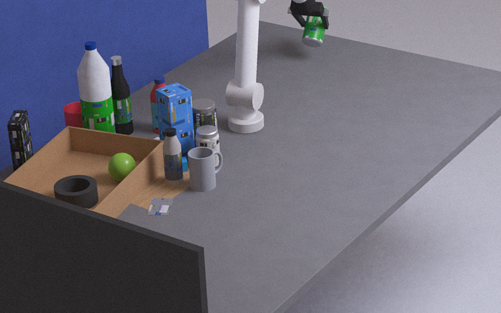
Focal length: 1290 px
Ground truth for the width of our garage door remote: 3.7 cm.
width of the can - 6 cm
